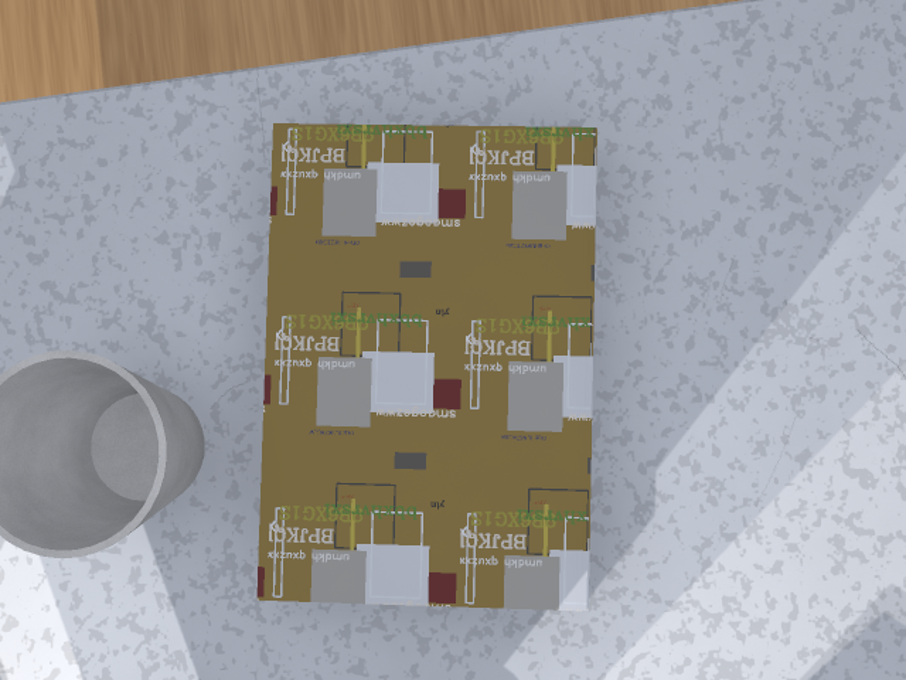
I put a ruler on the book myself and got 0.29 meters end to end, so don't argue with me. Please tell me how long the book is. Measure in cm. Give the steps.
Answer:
Real size = 29.0 cm (your figure)
No estimate is needed, so the answer is 29.0 cm.
